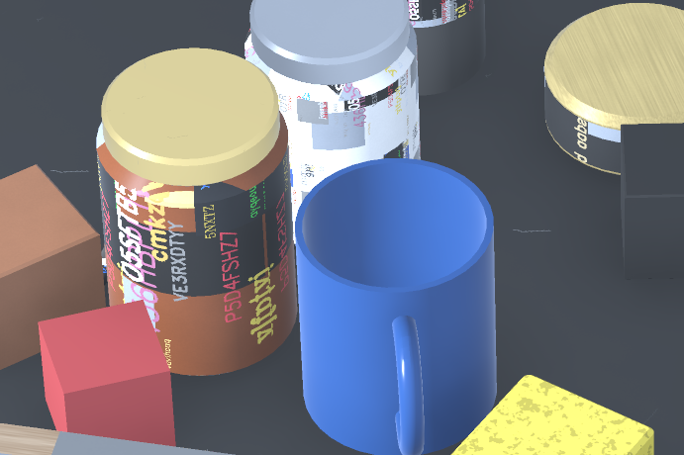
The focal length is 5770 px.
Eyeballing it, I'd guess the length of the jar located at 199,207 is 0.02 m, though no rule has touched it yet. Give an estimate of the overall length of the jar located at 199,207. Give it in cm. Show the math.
Depth ≈ 242.6 cm
Edge pixels: (186, 49), (208, 375)
Apparent size = √((208 − 186)² + (375 − 49)²) = 327 px
True size = depth × apparent size / focal length = 242.6 × 327 / 5770 = 13.7 cm
